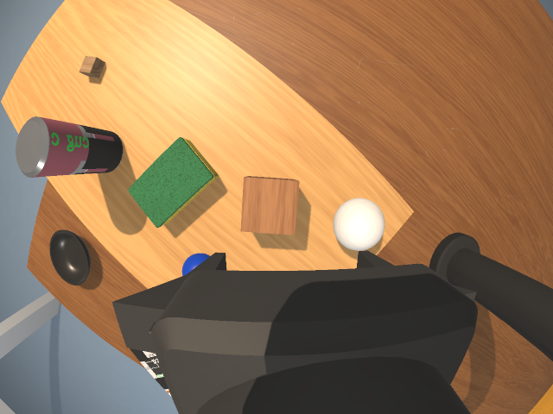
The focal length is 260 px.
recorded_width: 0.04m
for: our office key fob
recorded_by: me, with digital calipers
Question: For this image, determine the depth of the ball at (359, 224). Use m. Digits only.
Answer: 0.238

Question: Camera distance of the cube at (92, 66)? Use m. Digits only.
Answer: 0.232

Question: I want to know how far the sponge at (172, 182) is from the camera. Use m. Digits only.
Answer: 0.249

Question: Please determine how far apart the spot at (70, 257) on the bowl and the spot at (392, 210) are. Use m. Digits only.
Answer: 0.452

